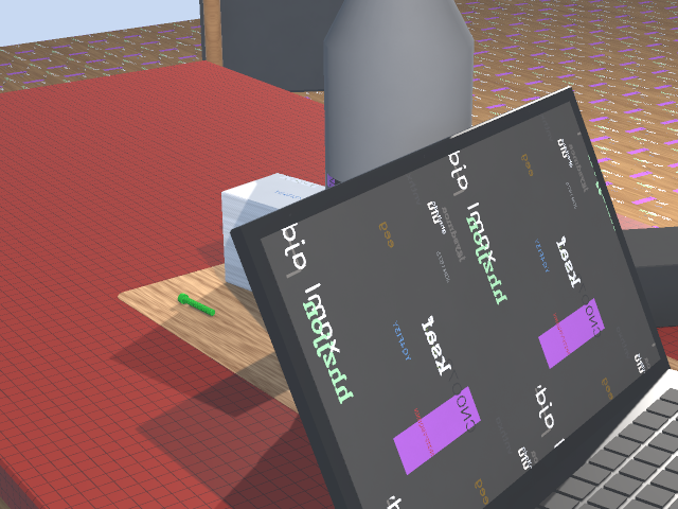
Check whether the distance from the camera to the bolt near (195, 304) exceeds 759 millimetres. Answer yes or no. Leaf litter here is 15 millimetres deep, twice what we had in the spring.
yes
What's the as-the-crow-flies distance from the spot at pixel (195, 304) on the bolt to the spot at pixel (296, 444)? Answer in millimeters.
215 millimetres
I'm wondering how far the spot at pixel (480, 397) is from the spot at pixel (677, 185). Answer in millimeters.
3042 millimetres
